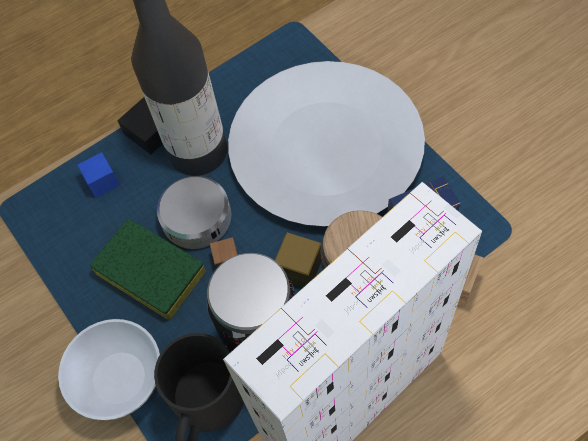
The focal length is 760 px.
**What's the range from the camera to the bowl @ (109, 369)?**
Approximately 843 mm

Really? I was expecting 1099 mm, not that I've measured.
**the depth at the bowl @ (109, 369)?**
Approximately 843 mm

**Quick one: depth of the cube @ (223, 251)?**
Approximately 875 mm

